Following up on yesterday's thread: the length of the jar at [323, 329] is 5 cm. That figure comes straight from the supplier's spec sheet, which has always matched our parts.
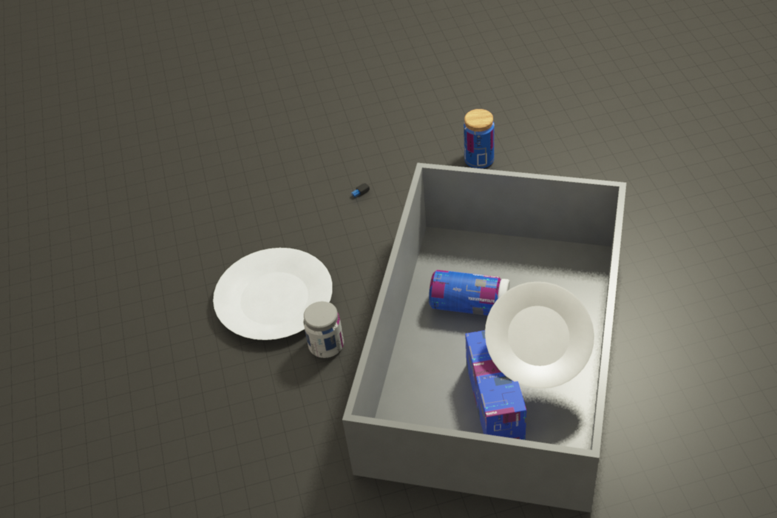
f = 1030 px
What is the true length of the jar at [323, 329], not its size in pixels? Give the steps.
True size = 5.0 cm, as given
So the length is 5.0 cm.
